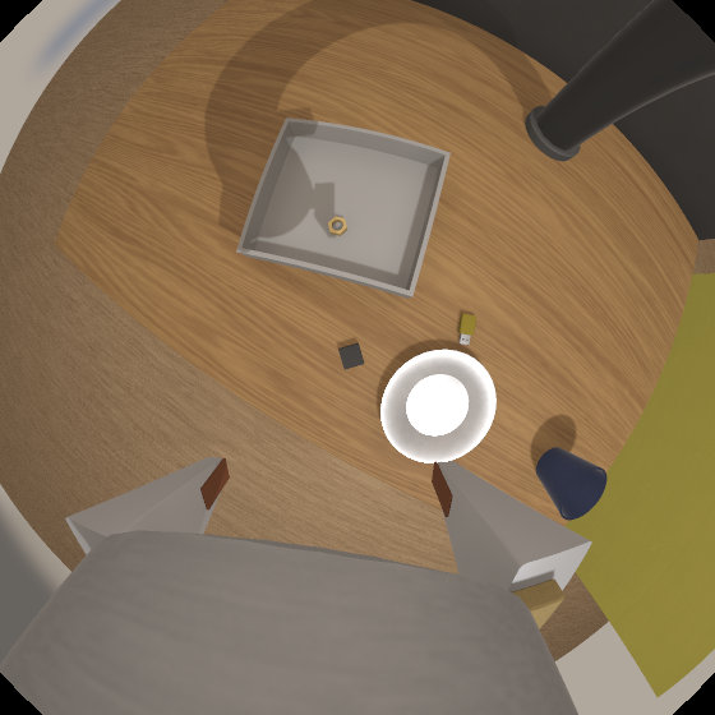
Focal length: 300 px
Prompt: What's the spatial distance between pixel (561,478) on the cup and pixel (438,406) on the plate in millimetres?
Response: Just about 191 mm.

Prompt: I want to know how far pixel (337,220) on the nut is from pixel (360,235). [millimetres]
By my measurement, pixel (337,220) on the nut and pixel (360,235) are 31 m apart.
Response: About 31 mm, going by the photo. Is 31 m a typo?

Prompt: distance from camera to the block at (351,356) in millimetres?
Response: 328 mm, roughly.

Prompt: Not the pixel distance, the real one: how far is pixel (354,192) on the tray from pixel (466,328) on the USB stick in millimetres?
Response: Straight line: 205 mm.

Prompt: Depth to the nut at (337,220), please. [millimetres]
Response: 305 mm.

